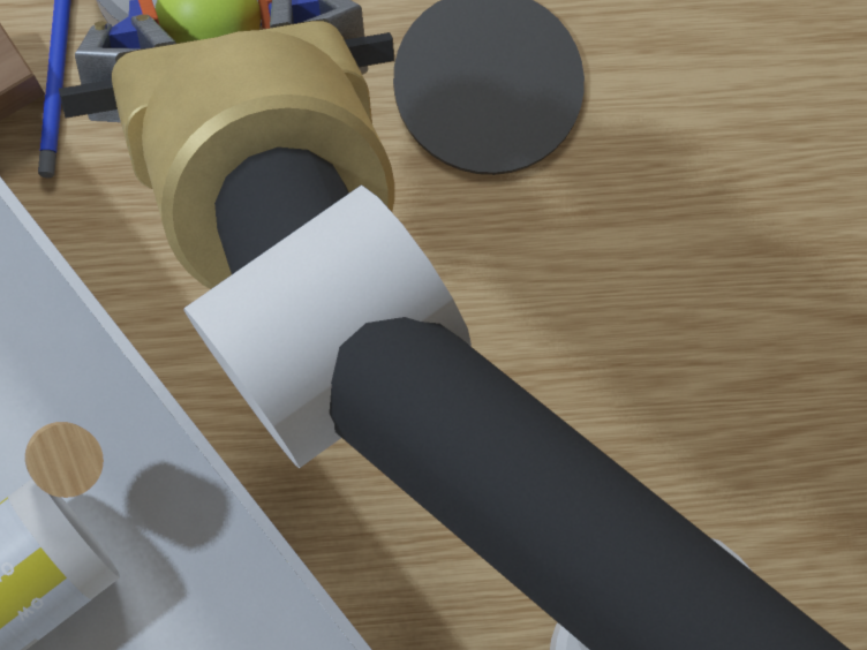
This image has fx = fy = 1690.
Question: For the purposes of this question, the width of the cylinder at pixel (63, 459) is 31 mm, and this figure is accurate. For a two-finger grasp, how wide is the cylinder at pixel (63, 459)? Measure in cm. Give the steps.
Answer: Real size ≈ 3.1 cm (from the question)
No estimate is needed, so the answer is 3.1 cm.
